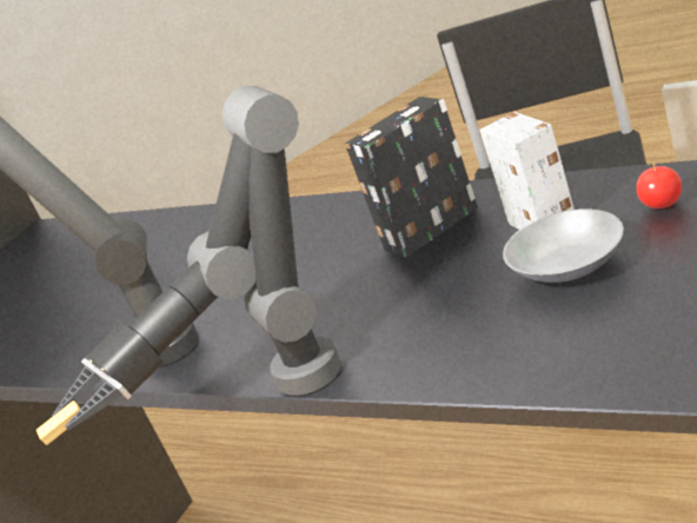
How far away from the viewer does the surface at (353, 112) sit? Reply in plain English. In camera coordinates, the surface at (353, 112) has a depth of 15.8 ft.
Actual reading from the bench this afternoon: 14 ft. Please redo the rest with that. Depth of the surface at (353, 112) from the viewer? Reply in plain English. In camera coordinates, the surface at (353, 112) has a depth of 14 ft.
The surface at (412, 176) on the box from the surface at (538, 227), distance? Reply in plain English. Taking depth into account, the surface at (412, 176) on the box and the surface at (538, 227) are 0.6 ft apart.
